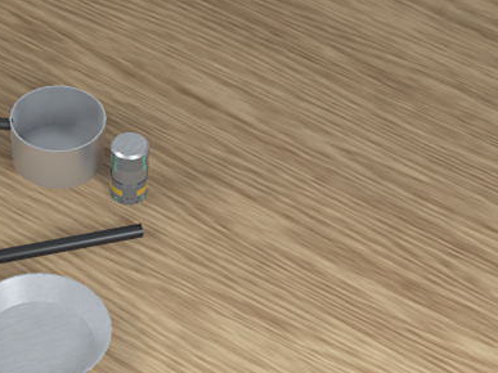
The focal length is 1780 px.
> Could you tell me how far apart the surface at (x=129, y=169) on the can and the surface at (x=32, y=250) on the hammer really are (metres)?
approx 0.22 m
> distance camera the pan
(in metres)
Looks like 2.93 m.
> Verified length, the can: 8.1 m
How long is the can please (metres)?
Roughly 0.13 m. The 8.1 m figure must have the wrong number or unit.
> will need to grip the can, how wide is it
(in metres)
0.06 m
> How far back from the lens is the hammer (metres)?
Close to 3.03 m.
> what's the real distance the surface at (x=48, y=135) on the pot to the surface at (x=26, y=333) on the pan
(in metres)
Just about 0.47 m.
